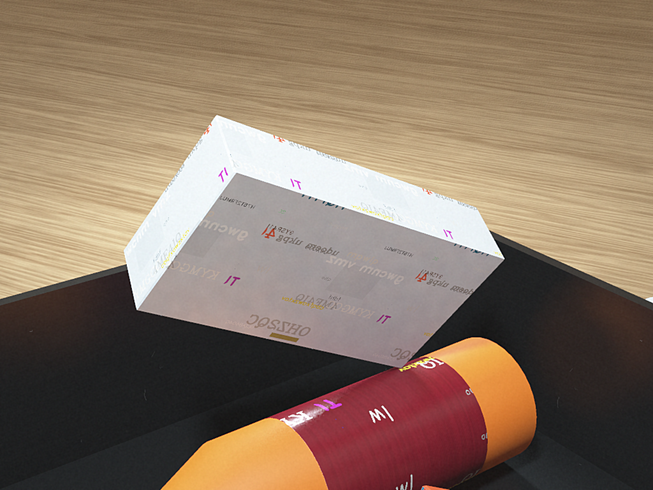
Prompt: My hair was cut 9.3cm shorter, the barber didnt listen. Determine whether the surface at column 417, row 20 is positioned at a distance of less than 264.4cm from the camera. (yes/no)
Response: Yes.

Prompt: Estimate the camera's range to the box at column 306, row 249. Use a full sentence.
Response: Seen from the camera, the box at column 306, row 249 lies at a depth of 51.9cm.

